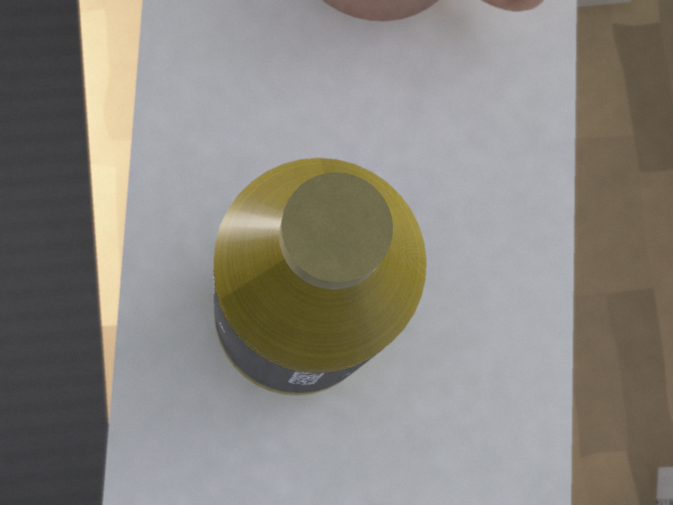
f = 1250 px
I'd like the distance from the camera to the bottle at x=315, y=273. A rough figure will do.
approx. 13 inches
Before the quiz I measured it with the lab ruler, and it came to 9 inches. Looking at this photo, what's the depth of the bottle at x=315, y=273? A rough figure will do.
9 inches
